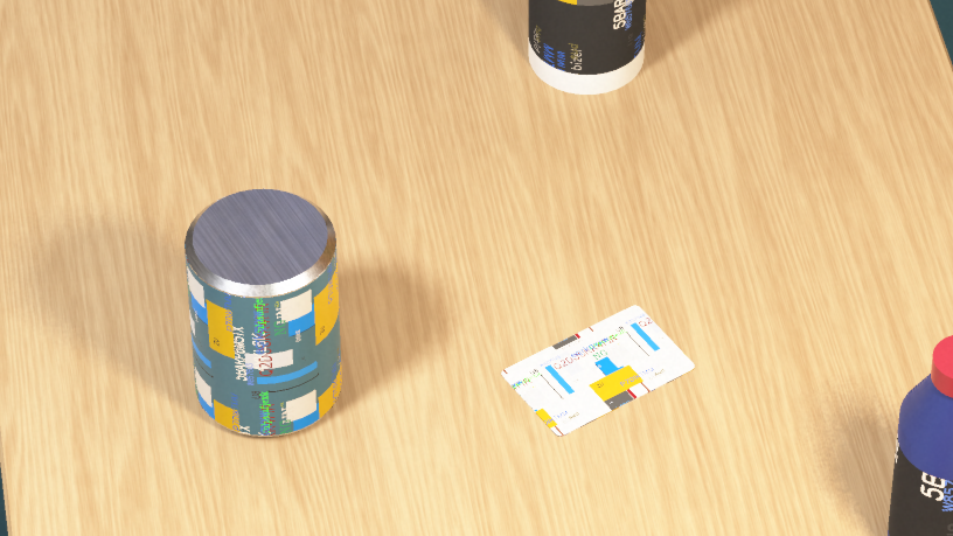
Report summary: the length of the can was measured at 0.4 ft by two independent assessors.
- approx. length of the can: 0.4 ft
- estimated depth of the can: 6.4 ft
